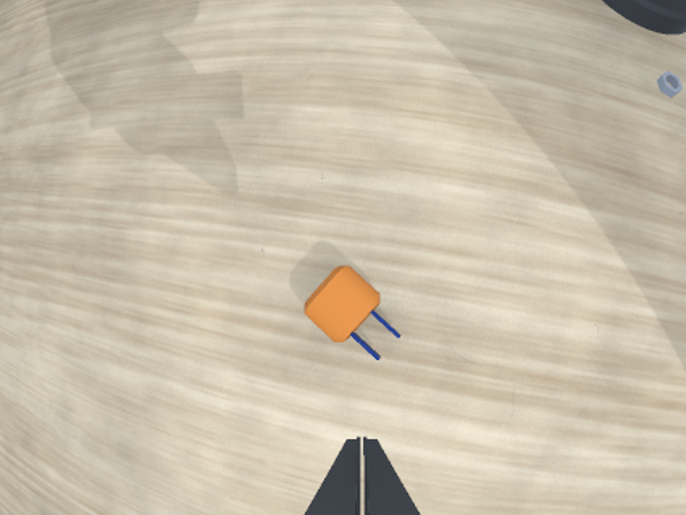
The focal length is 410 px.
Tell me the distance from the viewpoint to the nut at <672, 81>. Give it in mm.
162 mm.
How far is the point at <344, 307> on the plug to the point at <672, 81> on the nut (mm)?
221 mm.
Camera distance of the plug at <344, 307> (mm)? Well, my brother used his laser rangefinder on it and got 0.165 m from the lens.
165 mm.
